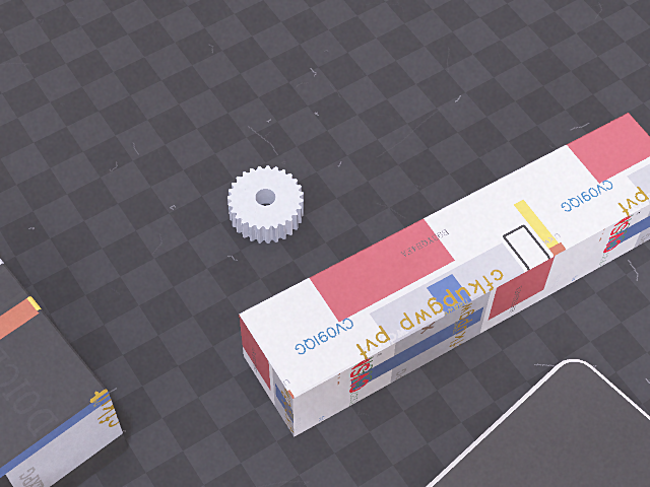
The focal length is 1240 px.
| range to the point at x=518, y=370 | 54 cm. |
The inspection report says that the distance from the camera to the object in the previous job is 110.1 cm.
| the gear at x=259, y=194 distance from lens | 57.5 cm. |
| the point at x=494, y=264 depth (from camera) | 52 cm. |
